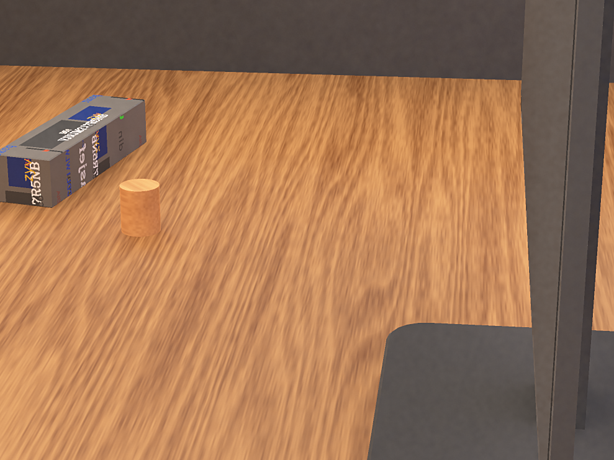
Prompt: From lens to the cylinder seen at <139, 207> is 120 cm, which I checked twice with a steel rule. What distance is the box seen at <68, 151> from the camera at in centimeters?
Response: 128.4 cm

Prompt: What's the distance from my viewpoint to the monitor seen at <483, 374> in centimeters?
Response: 95.8 cm

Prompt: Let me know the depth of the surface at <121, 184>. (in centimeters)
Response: 121.2 cm

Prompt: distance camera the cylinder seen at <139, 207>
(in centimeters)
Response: 120 cm

